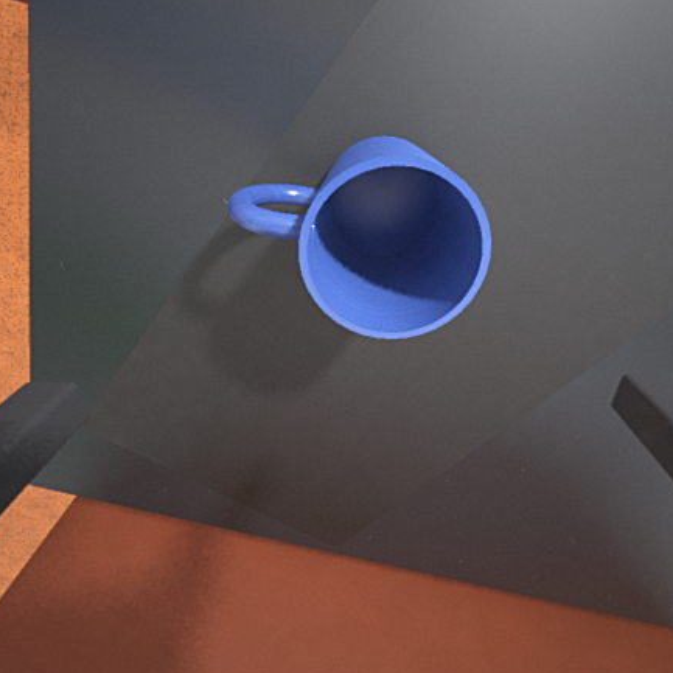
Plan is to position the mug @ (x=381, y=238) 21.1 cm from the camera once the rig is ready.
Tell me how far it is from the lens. ~22.2 cm.
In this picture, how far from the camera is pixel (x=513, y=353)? ~26.6 cm.
